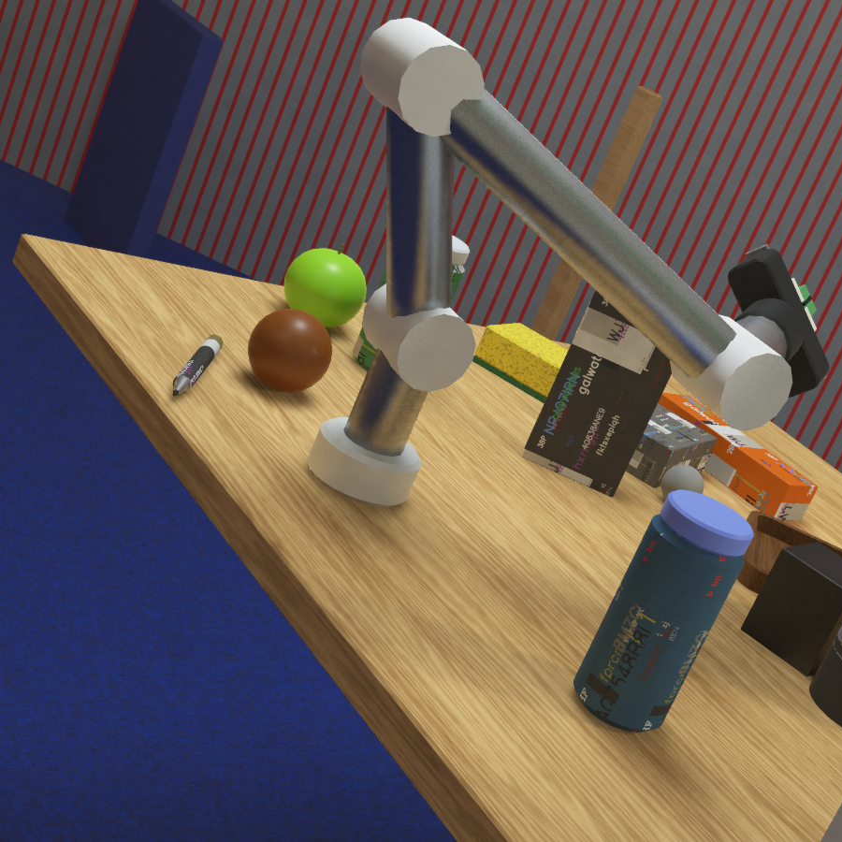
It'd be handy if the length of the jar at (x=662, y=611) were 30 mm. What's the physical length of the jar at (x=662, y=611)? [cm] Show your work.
Distance: about 93.5 cm
Edge pixels: (607, 722), (717, 501)
Apparent size = sqrt((717 - 607)^2 + (722 - 501)^2) = 247 px
Focal length: about 1530 px
Actual size = distance * apparent size / focal length = 93.5 * 247 / 1530 = 15.1 cm
